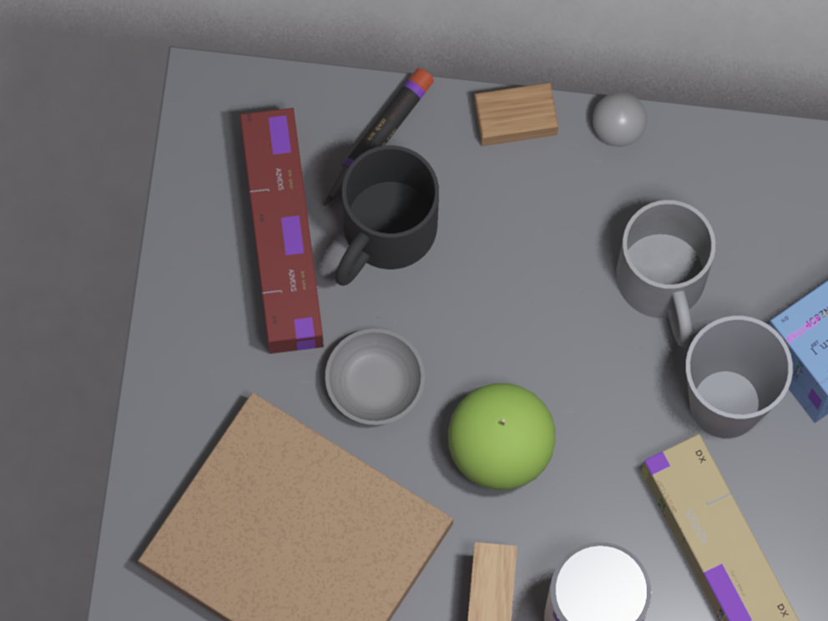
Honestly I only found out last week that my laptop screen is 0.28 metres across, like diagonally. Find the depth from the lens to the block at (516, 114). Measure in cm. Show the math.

True size: about 6.1 cm
Edge pixels: (477, 120), (554, 108)
Size in the image = sqrt((554 - 477)^2 + (120 - 108)^2) = 78 px
Focal length: about 3500 px
Depth = focal length * true size / size in the image = 3500 * 6.1 / 78 = 273.7 cm
